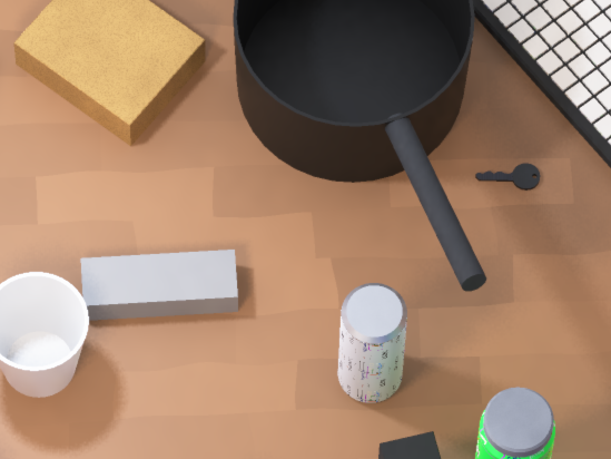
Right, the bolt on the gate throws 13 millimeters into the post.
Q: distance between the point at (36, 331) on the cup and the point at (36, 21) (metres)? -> Estimated: 0.27 m.
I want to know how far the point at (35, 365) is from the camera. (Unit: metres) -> Somewhere near 3.8 m.
